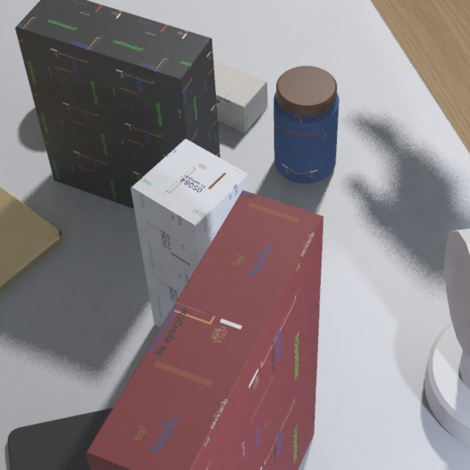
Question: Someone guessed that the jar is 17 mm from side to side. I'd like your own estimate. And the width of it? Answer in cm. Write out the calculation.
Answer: Distance: about 105.8 cm
Endpoints: (274, 124), (337, 124)
Size in the image = 337 - 274 = 63 px
Focal length: about 1060 px
True size = distance * size in the image / focal length = 105.8 * 63 / 1060 = 6.3 cm
